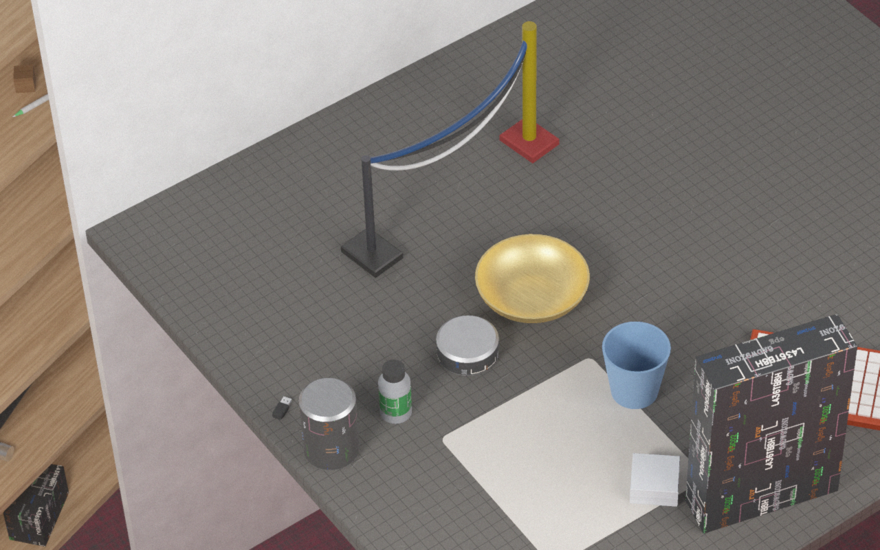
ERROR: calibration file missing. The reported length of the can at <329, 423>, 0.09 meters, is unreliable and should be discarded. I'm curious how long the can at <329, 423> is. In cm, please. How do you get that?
Distance from the camera ≈ 355.8 cm
Edges: (325, 377), (333, 469)
Size in pixels = √((333 - 325)² + (469 - 377)²) = 92 px
Focal length ≈ 2720 px
Real size = distance from the camera · size in pixels / focal length = 355.8 · 92 / 2720 = 12.0 cm
